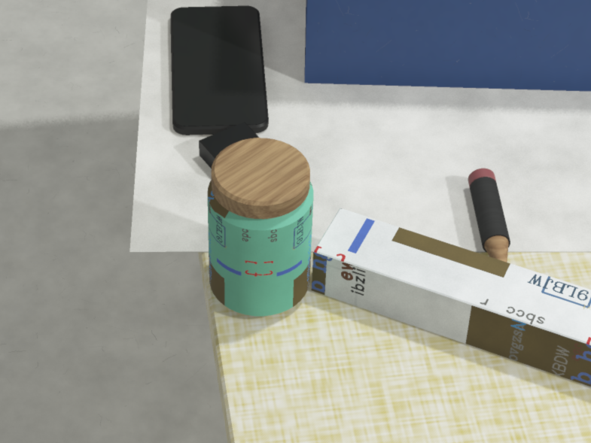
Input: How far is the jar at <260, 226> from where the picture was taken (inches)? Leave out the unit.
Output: 36.4
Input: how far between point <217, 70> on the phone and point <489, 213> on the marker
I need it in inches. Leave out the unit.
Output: 9.6
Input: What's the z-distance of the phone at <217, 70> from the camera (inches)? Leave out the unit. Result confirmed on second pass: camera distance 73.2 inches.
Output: 73.2
